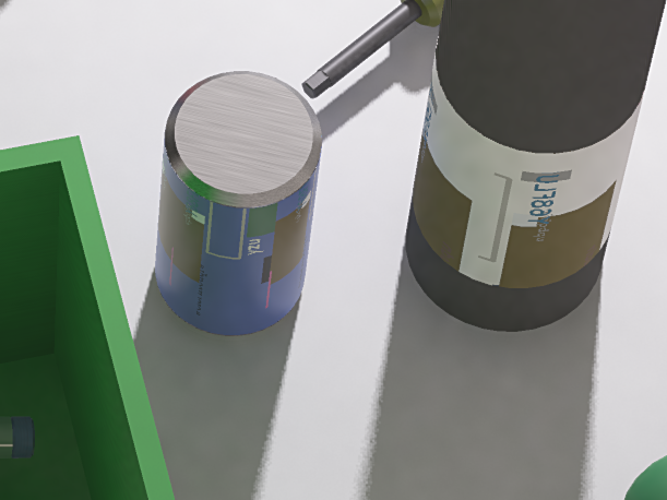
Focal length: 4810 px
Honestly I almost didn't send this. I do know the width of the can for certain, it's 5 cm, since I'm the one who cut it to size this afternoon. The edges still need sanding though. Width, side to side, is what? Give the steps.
Physical size ≈ 5.0 cm (given)
So the width is 5.0 cm.
